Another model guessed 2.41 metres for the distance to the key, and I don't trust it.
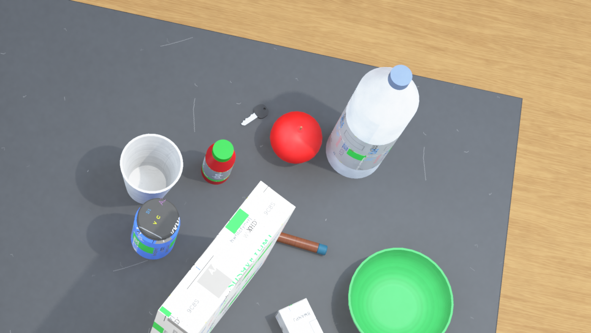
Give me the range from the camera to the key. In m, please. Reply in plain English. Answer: The distance from the camera to the key is 2.19 metres.
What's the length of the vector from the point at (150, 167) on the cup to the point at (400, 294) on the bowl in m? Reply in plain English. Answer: Going straight from the point at (150, 167) on the cup to the point at (400, 294) on the bowl covers 0.42 metres.
